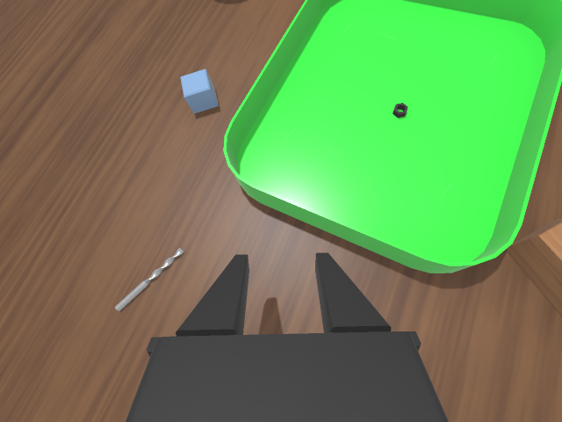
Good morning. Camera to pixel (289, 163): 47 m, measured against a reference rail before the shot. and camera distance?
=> 47 m can't be right. It looks like about 0.232 m.
